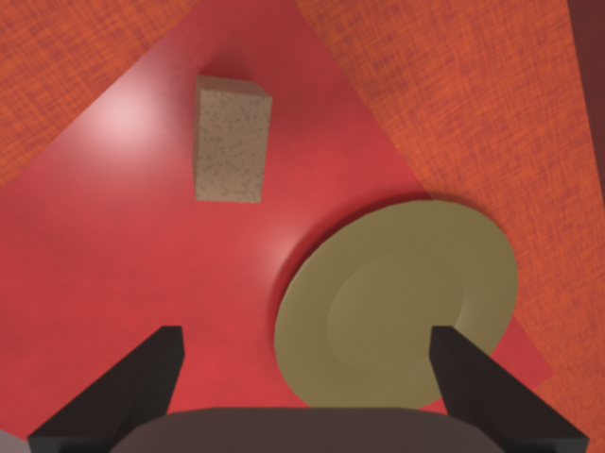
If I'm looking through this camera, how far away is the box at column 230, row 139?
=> The box at column 230, row 139 sits about 10.4 inches away.
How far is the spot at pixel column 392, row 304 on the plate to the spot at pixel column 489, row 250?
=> Approximately 4.2 inches.
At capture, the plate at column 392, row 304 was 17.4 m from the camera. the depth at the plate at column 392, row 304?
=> That 17.4 m doesn't fit this picture. I'd estimate 17.4 inches.
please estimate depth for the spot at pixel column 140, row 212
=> 13.6 inches or so.
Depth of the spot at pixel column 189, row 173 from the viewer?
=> The camera is 13.5 inches from the spot at pixel column 189, row 173.
